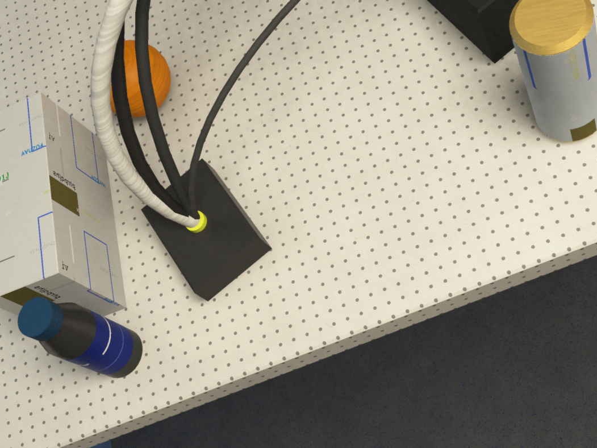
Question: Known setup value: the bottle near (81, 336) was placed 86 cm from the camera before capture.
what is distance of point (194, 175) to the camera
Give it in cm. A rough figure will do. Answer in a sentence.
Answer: Seen from the camera, point (194, 175) lies at a depth of 89 cm.

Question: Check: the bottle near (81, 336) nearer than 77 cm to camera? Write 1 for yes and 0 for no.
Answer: 0

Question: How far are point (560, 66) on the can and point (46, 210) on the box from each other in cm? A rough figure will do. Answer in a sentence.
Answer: Measured in 3D, the distance from point (560, 66) on the can to point (46, 210) on the box is 52 cm.

